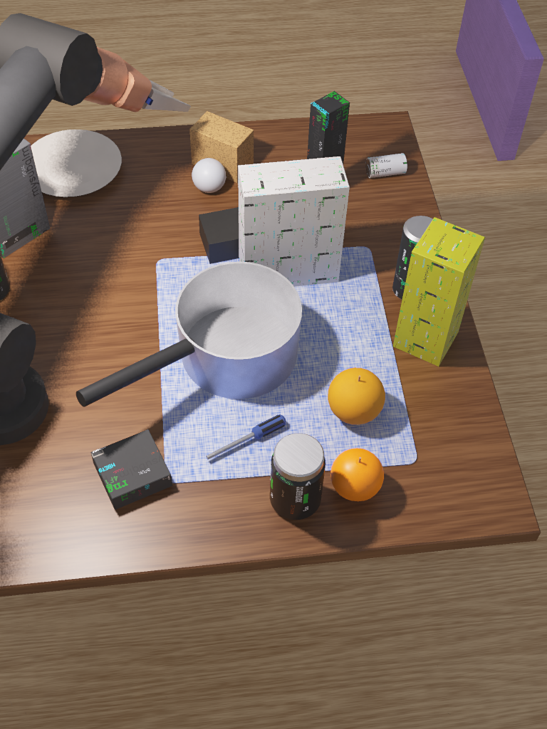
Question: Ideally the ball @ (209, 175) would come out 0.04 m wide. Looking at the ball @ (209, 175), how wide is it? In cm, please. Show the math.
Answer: Distance from the camera ≈ 152.3 cm
Edge pixels: (192, 175), (225, 175)
Size in the image = 225 - 192 = 33 px
Focal length ≈ 960 px
Actual size = distance from the camera * size in the image / focal length = 152.3 * 33 / 960 = 5.2 cm
